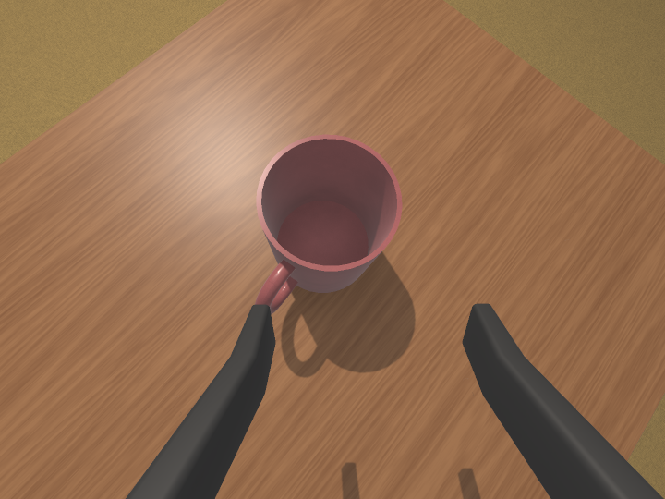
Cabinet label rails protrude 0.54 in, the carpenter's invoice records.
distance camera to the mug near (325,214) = 12 in
